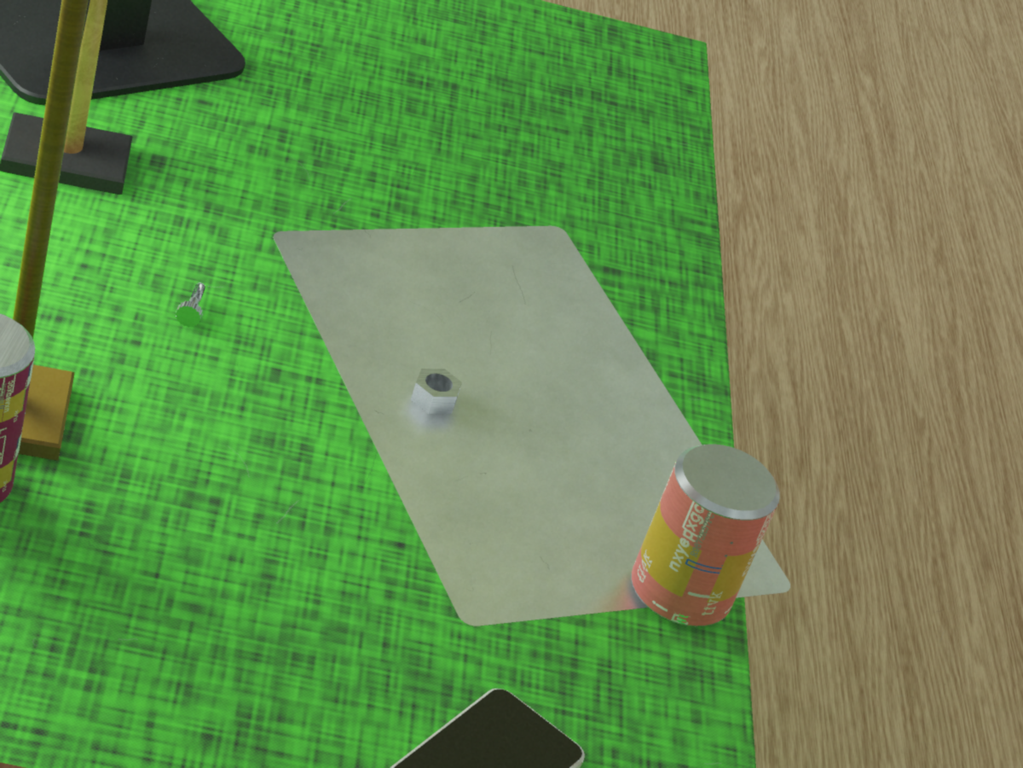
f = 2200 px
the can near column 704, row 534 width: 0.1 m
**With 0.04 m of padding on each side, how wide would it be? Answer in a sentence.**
It works out to 0.18 m.

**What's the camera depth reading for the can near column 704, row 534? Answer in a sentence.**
The camera sees the can near column 704, row 534 at a depth of 2.03 m.

